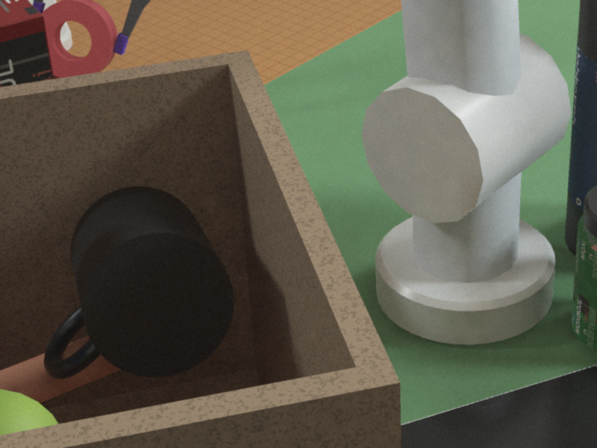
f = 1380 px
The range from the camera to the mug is 68.8 cm.
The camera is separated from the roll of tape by 108.7 cm.
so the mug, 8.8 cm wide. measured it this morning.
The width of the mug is 8.8 cm.
